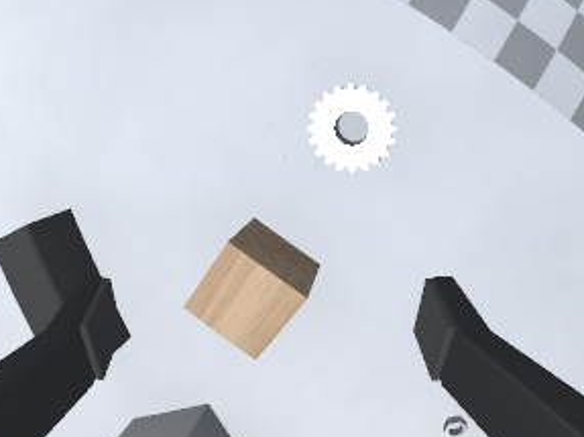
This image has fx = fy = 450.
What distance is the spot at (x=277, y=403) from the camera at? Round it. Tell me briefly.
Maybe 20 centimetres.
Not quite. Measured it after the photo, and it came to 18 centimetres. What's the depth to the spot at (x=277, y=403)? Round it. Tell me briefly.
It's 18 centimetres, as stated.
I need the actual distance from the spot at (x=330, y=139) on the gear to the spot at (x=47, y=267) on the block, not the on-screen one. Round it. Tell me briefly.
Straight line: 11 centimetres.
